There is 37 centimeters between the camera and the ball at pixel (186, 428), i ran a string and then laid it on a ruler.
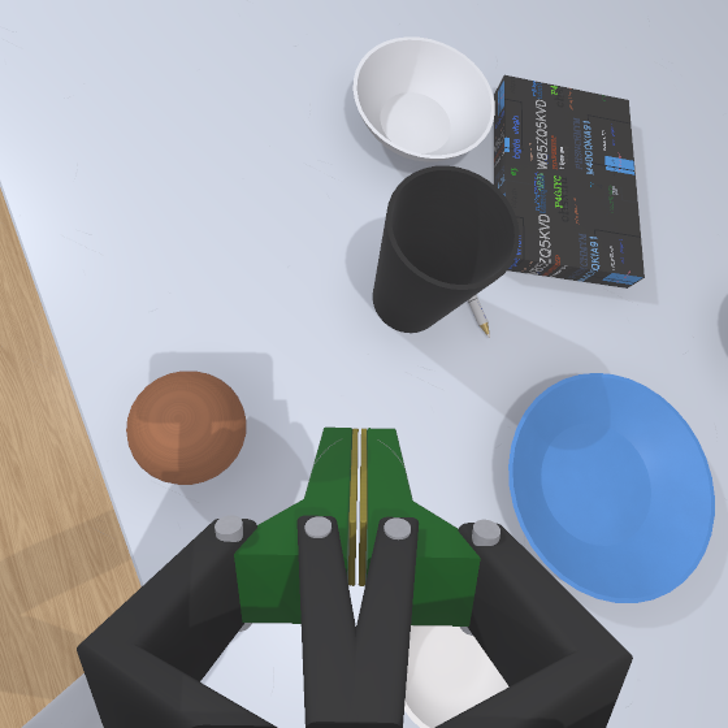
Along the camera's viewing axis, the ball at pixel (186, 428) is 37 centimeters out.
